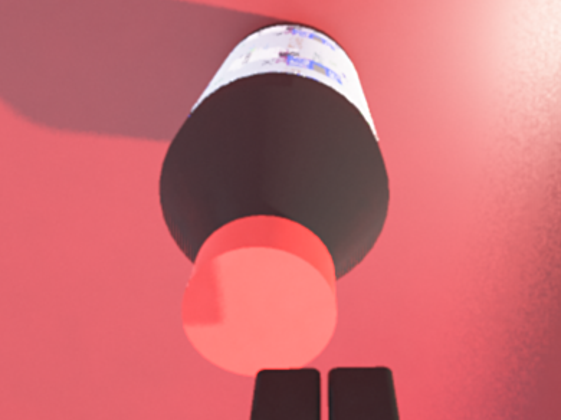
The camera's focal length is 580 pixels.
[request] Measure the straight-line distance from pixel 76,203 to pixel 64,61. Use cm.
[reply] 7.3 cm.
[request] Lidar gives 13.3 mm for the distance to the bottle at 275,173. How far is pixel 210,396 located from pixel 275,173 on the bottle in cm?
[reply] 25.8 cm.
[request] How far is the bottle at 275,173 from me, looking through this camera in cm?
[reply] 13.3 mm can't be right. It looks like about 13.3 cm.
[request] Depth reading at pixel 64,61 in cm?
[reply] 27.5 cm.
